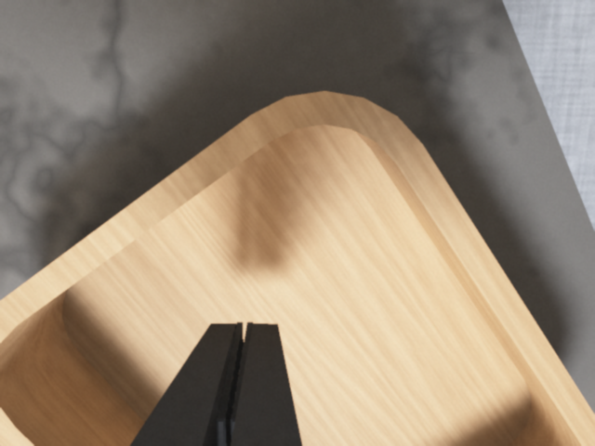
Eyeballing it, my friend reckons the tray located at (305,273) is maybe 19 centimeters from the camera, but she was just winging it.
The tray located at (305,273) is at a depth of 14 centimeters.
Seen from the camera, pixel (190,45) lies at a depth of 13 centimeters.
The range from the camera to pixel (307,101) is 10 centimeters.
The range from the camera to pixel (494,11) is 13 centimeters.
